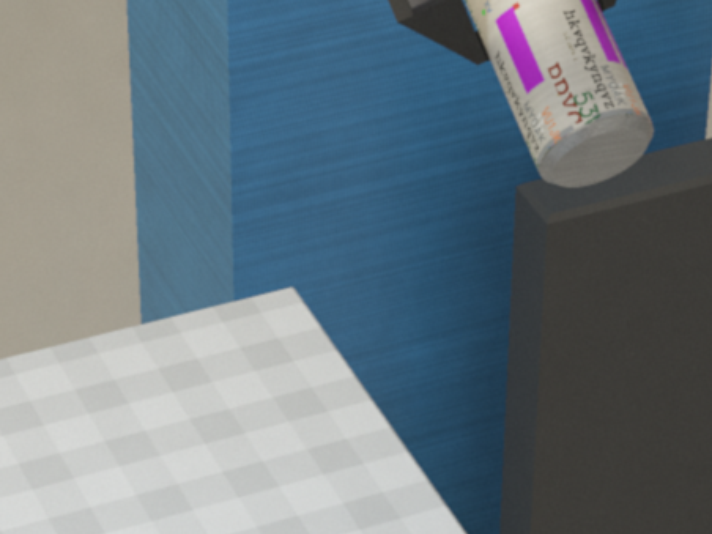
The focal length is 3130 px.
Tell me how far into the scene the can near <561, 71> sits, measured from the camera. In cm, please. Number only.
134
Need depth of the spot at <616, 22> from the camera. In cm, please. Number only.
202
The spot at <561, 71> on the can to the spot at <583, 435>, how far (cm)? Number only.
73
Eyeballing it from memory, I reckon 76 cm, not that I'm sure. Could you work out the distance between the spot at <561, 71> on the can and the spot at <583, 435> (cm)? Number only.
73
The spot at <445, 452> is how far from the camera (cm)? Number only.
217
